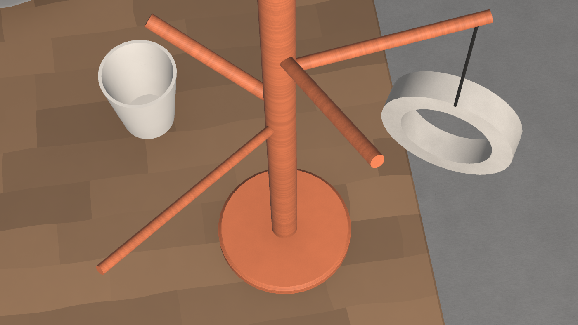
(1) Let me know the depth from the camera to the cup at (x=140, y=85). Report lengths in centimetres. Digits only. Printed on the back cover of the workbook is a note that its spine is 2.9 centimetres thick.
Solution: 101.9
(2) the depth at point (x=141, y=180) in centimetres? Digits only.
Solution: 99.9
